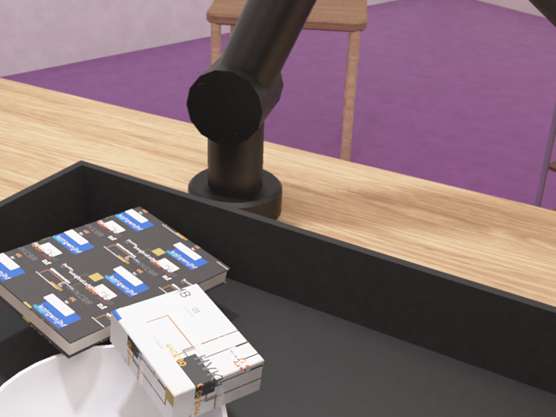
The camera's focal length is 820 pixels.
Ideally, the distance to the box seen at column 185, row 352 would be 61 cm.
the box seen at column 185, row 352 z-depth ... 55 cm.
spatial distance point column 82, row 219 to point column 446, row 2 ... 381 cm.
